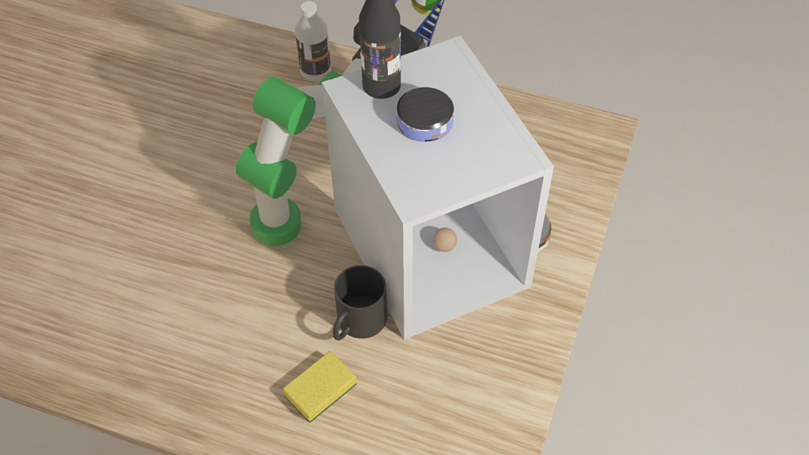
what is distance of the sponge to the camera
Close to 1.58m.
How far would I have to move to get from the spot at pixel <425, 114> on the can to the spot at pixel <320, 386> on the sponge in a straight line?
Somewhere around 0.46m.
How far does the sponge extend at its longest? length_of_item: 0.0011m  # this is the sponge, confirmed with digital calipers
That 0.0011m doesn't fit this picture. I'd estimate 0.1m.
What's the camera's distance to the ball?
Close to 1.71m.
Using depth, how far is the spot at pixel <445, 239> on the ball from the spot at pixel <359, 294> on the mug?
They're about 0.17m apart.
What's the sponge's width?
Roughly 0.07m.
